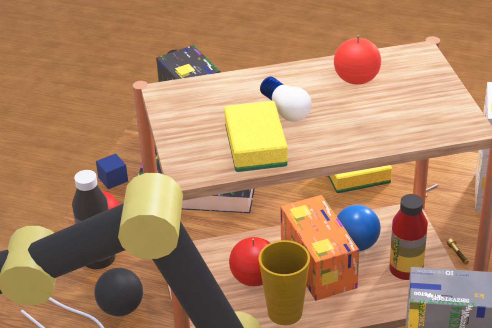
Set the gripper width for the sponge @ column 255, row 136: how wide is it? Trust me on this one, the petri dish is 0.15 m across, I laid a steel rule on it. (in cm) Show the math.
Distance from the camera ~ 124.3 cm
Endpoints: (228, 139), (283, 132)
Size in pixels = sqrt((283 - 228)**2 + (139 - 132)**2) = 55 px
Focal length ~ 1070 px
Real size = distance from the camera * size in pixels / focal length = 124.3 * 55 / 1070 = 6.4 cm
